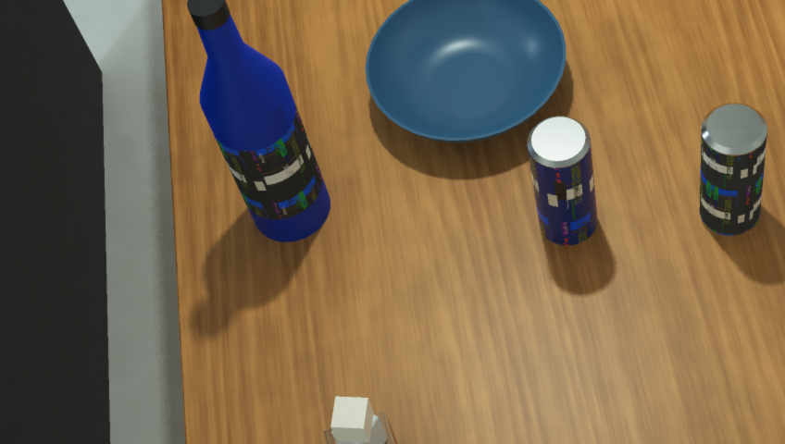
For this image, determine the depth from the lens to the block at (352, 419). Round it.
111 centimetres.
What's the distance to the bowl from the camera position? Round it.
143 centimetres.
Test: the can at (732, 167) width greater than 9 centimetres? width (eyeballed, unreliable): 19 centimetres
No.
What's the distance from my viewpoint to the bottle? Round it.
121 centimetres.
